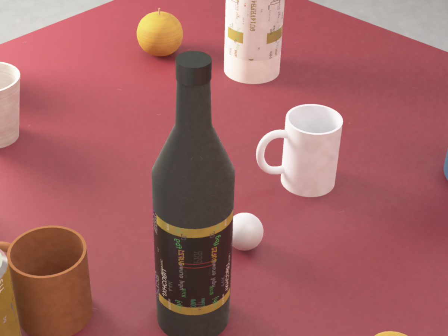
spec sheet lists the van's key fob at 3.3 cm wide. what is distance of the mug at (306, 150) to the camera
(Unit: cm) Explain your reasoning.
Real size ≈ 9.9 cm
Endpoints: (258, 143), (338, 154)
Size in pixels = sqrt((338 - 258)^2 + (154 - 143)^2) = 81 px
Focal length ≈ 790 px
Distance = focal length * real size / size in pixels = 790 * 9.9 / 81 = 96.6 cm
